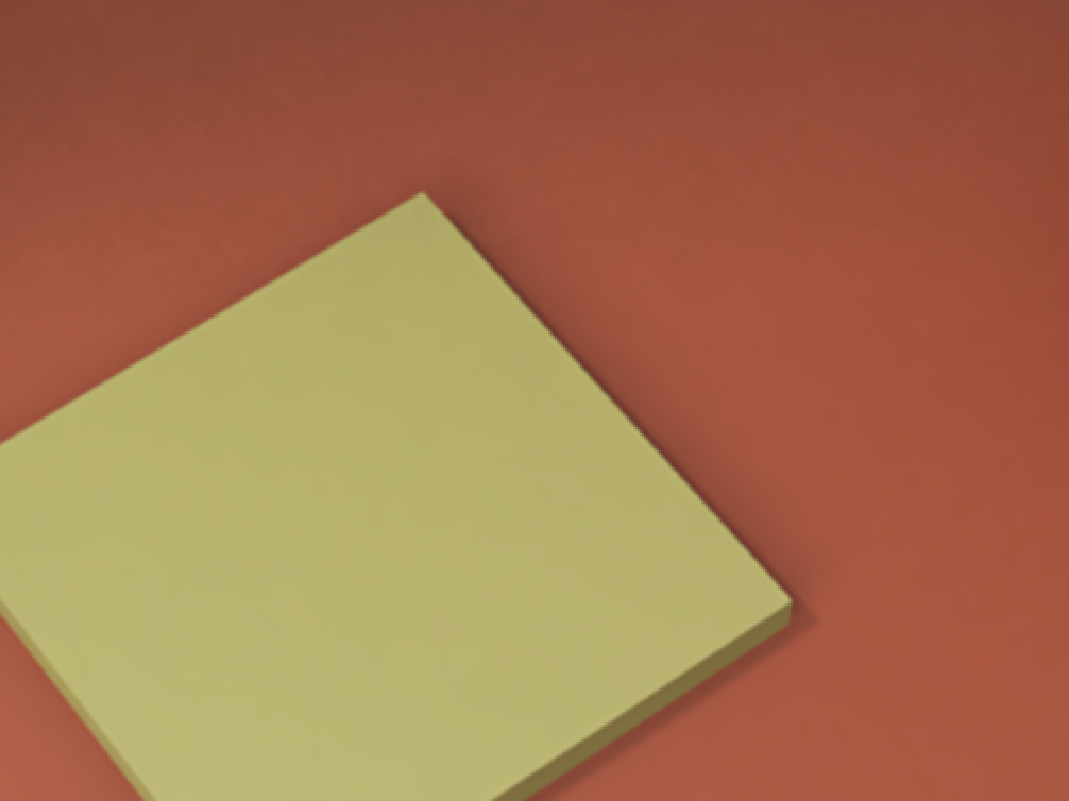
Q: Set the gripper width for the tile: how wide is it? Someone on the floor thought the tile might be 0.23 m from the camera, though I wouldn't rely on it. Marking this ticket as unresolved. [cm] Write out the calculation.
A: Distance from the camera ~ 44.4 cm
Edges: (93, 732), (602, 392)
Size in pixels = sqrt((602 - 93)**2 + (732 - 392)**2) = 612 px
Focal length ~ 3590 px
True size = distance from the camera * size in pixels / focal length = 44.4 * 612 / 3590 = 7.6 cm
